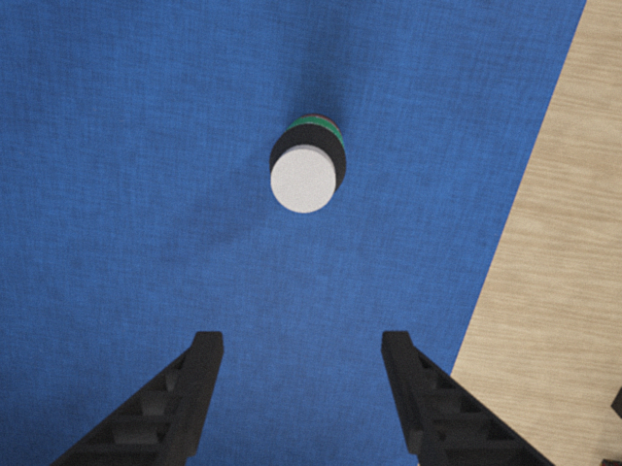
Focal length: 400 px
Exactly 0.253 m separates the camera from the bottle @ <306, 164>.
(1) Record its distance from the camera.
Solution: 0.253 m
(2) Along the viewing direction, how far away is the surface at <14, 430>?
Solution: 0.581 m
